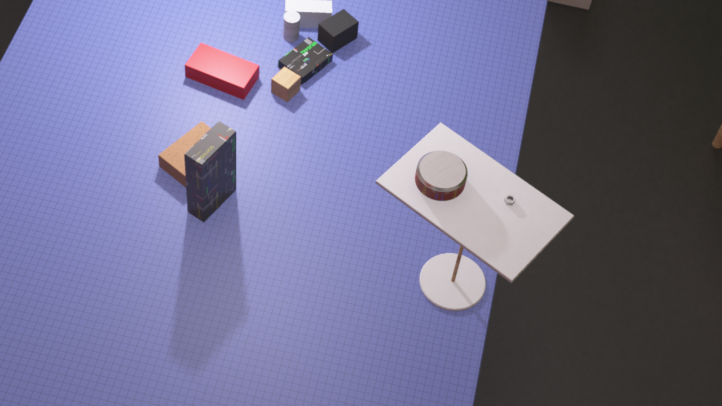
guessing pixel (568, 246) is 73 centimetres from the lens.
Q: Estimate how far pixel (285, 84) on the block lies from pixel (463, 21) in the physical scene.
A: 45 centimetres.
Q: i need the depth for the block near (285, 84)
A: 247 centimetres.
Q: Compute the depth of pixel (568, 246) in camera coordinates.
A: 334 centimetres.
